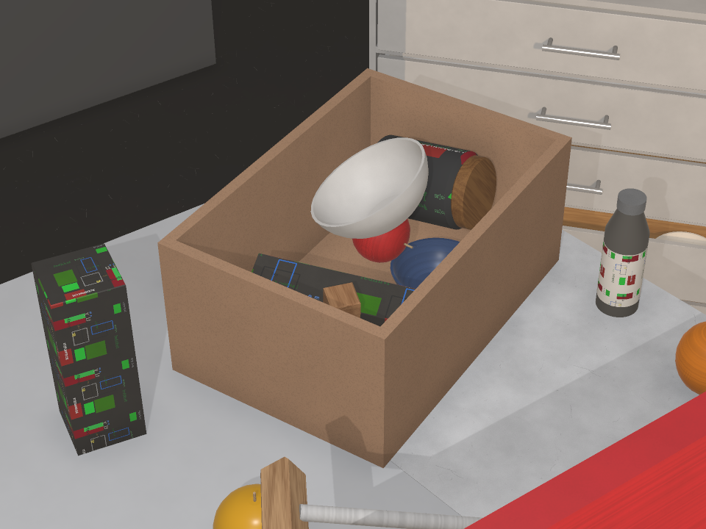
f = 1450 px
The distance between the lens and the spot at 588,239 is 2.66 m.
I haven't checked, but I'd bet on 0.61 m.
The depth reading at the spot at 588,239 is 2.66 m.
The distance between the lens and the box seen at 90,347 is 1.35 m.
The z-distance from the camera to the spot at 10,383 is 1.51 m.
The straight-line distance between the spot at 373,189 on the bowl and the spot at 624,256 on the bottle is 0.28 m.
